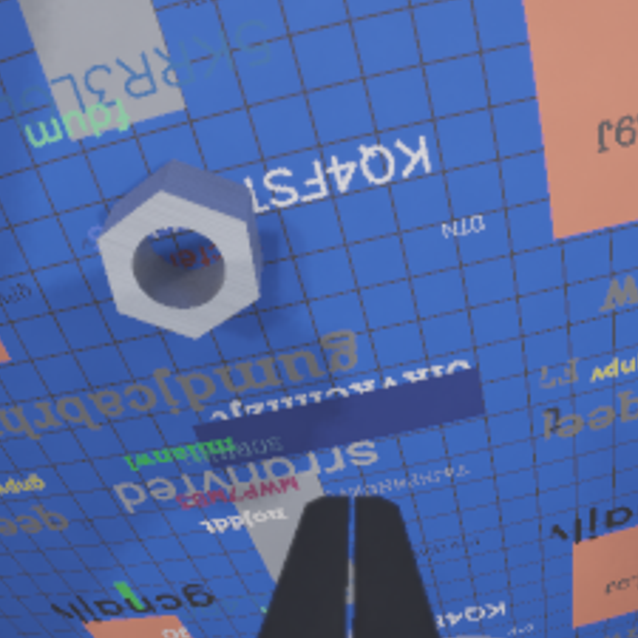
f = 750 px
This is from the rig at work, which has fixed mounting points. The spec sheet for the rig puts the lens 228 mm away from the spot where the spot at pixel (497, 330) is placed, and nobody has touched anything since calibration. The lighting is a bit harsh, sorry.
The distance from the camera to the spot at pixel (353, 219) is 205 mm.
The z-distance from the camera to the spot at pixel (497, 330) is 228 mm.
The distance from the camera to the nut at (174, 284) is 205 mm.
